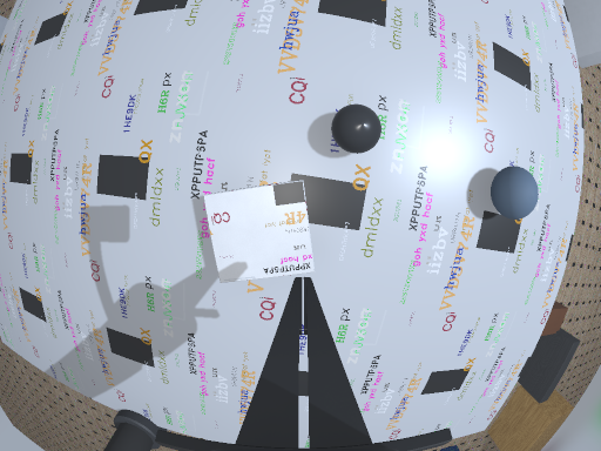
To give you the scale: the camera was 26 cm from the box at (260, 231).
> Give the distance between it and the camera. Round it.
I'll go with the given 26 cm.
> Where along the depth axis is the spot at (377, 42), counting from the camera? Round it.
The depth is 26 cm.
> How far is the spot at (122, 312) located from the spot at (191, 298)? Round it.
13 cm
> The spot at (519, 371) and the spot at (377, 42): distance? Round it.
Straight line: 64 cm.
